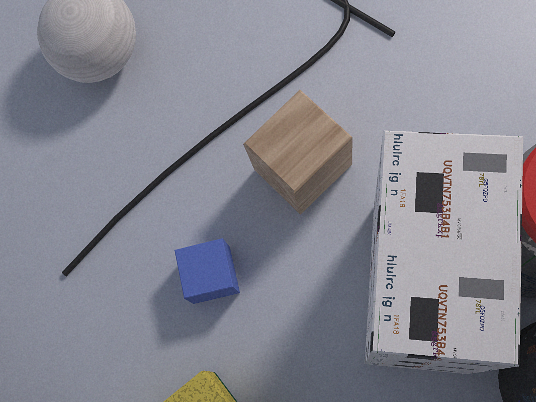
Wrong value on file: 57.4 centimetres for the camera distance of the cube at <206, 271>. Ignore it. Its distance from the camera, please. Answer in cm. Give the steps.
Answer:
True span ≈ 3.4 cm
Endpoints: (180, 277), (233, 265)
Span in the image = sqrt((233 - 180)^2 + (277 - 265)^2) = 54 px
Focal length ≈ 780 px
Depth = focal length * true span / span in the image = 780 * 3.4 / 54 = 49.1 cm
